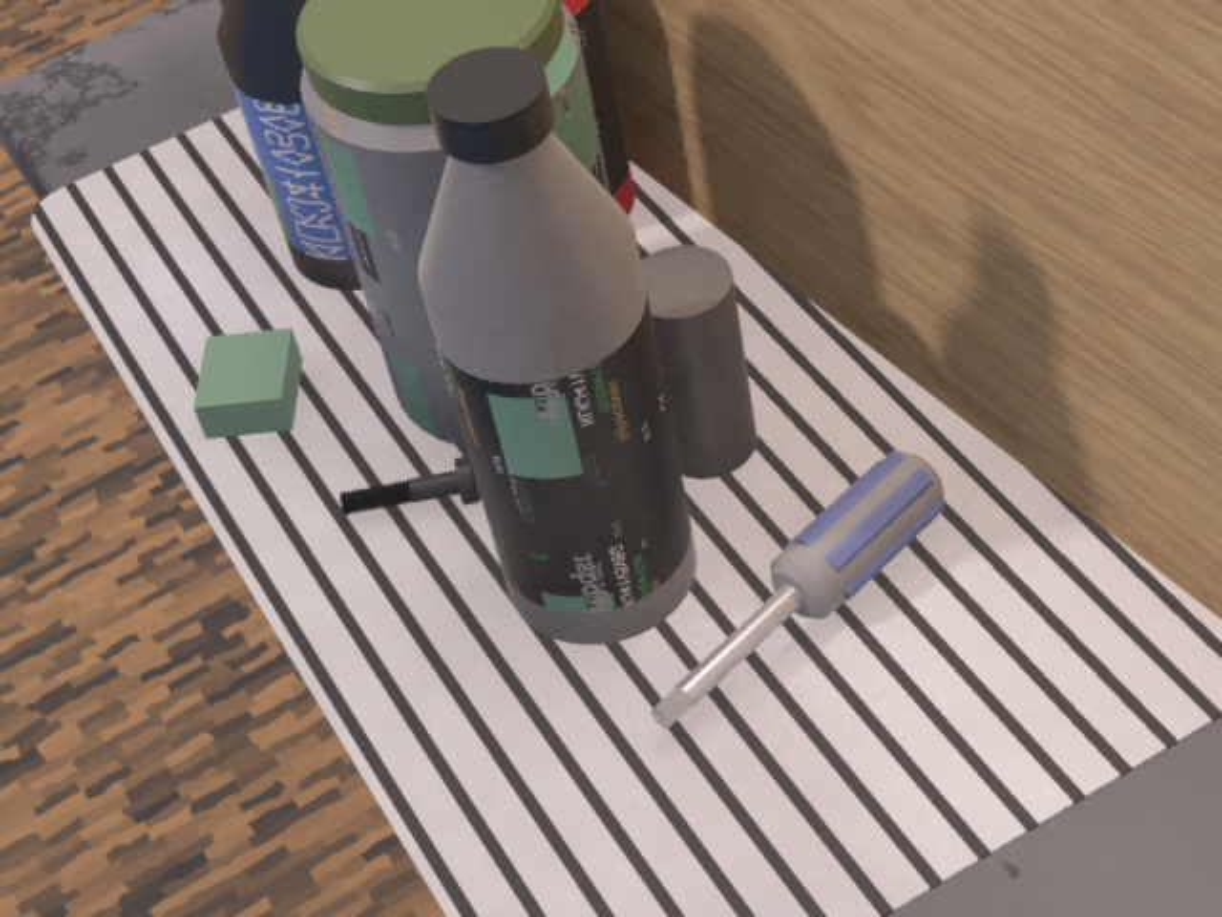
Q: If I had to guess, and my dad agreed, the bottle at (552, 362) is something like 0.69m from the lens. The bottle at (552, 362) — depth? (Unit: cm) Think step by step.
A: True span ≈ 5.7 cm
Endpoints: (444, 365), (652, 324)
Span in the image = √((652 − 444)² + (365 − 324)²) = 212 px
Focal length ≈ 2200 px
Depth = focal length × true span ÷ span in the image = 2200 × 5.7 ÷ 212 = 59.2 cm
